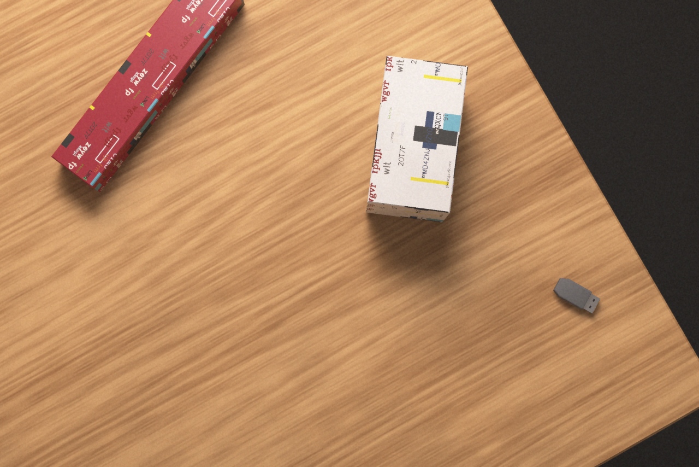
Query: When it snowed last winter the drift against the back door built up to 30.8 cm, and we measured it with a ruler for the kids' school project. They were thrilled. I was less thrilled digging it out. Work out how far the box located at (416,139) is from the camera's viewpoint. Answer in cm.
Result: 93.6 cm
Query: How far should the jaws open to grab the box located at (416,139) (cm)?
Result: 6.3 cm
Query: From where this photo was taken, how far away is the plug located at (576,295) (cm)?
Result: 99.3 cm
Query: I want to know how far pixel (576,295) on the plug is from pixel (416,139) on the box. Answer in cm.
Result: 19.1 cm
